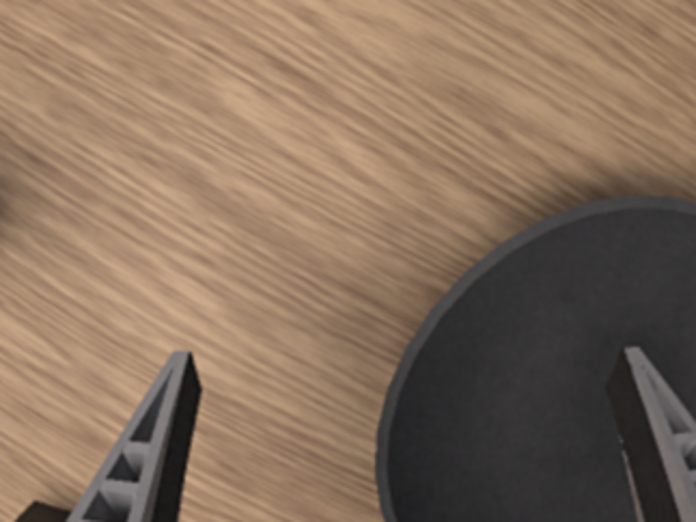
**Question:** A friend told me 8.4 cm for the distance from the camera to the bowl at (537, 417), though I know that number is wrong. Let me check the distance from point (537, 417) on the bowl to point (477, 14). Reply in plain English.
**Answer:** Going straight from point (537, 417) on the bowl to point (477, 14) covers 11.6 cm.

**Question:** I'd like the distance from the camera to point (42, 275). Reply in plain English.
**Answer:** Relative to the camera, point (42, 275) sits at a depth of 17.7 cm.

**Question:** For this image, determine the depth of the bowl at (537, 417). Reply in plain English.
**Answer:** The distance between the lens and the bowl at (537, 417) is 17.6 cm.

